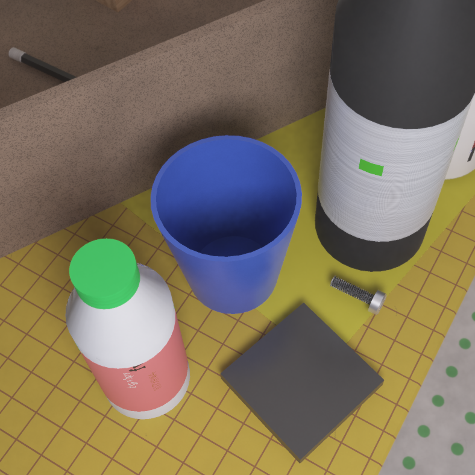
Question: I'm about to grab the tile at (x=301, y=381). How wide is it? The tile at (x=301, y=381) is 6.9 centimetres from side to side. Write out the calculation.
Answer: Physical size = 6.9 cm (as stated)
There's nothing to calculate: the width is 6.9 cm.
